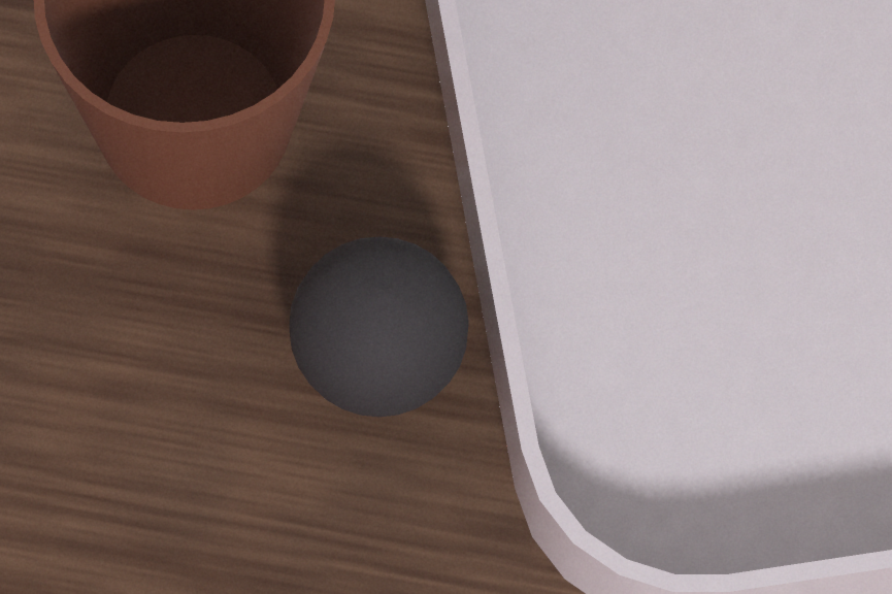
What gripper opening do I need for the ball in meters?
0.051
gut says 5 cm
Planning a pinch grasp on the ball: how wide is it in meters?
0.051
